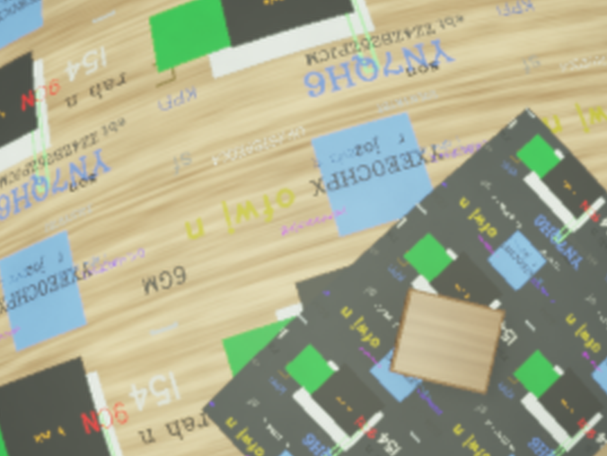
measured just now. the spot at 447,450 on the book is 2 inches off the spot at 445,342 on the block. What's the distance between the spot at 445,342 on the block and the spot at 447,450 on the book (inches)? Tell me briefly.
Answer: I'll go with the given 2 inches.
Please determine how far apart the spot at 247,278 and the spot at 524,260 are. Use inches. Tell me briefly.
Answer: Straight line: 4.7 inches.
